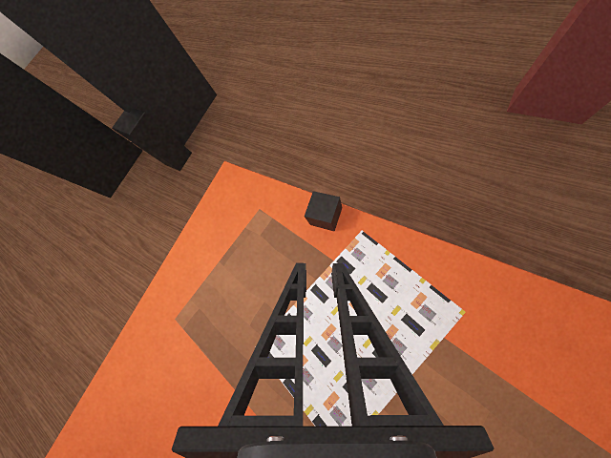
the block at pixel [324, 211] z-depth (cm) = 41.5
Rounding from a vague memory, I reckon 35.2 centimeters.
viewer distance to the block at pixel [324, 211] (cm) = 41.5
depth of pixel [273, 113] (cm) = 156
